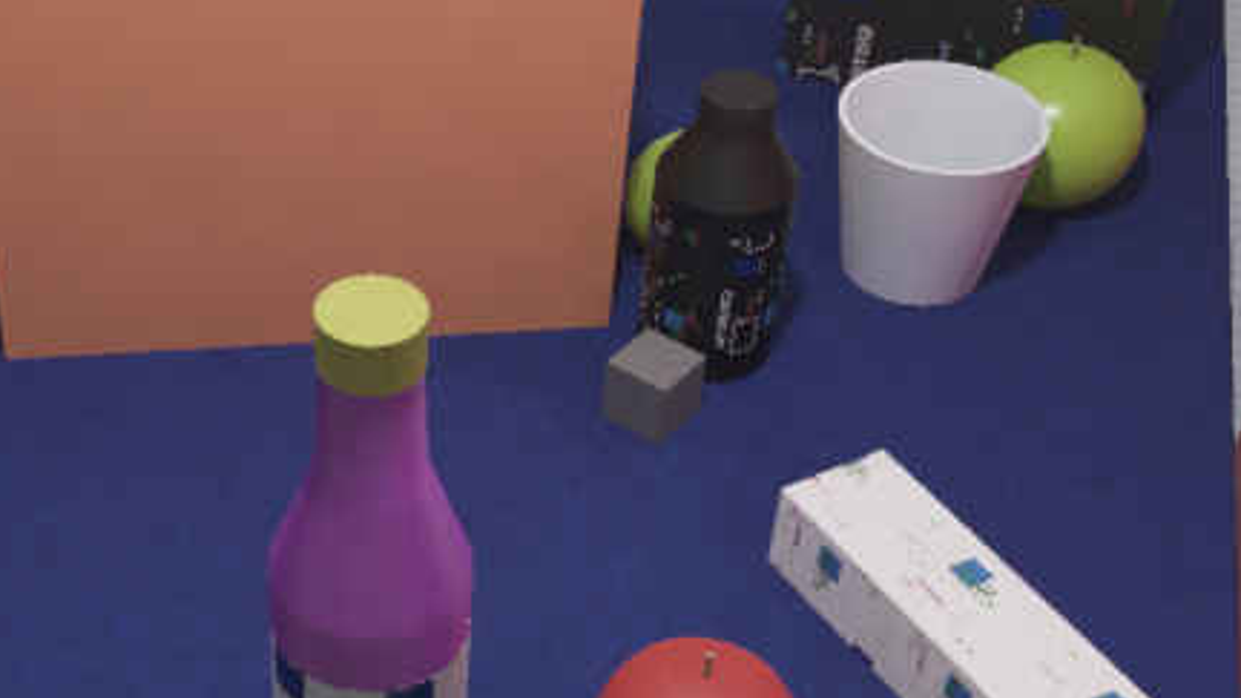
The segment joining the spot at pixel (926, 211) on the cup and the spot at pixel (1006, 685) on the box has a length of 25 cm.
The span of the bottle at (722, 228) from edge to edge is 5.6 cm.
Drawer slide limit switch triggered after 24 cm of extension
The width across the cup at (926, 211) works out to 7.4 cm.
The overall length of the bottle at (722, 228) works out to 11.7 cm.
